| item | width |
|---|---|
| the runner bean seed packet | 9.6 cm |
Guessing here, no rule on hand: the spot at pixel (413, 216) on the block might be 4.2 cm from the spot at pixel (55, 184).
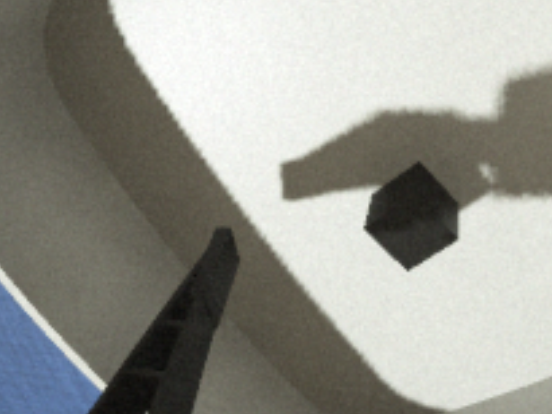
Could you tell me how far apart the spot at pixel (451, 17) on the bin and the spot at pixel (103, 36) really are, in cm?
10.4
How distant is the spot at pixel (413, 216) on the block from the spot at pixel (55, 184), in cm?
10.8
